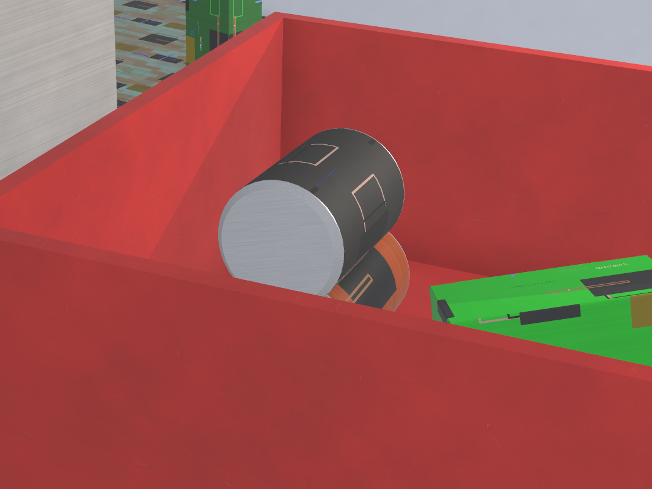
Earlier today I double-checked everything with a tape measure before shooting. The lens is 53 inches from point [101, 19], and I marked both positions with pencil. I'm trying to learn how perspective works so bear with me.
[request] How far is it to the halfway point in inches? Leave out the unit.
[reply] 26.5
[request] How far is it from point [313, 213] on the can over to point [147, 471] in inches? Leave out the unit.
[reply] 6.5
